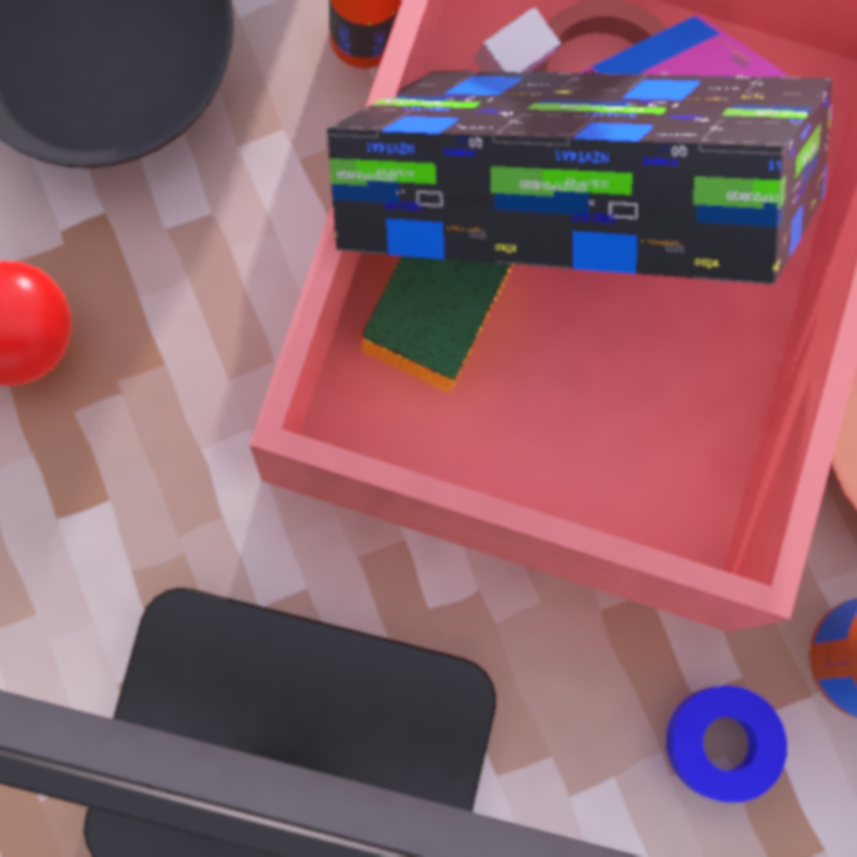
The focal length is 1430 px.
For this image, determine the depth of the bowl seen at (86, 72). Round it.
~94 centimeters.

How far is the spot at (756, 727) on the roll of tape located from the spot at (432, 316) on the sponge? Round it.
~31 centimeters.

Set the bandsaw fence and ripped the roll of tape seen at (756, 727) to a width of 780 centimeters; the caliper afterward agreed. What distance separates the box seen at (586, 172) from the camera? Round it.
~70 centimeters.

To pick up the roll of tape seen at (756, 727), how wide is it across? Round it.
I think there's been a mix-up: it looks like 7 centimeters, not 780 centimeters.

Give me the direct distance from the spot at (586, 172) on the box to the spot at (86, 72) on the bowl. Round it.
~39 centimeters.

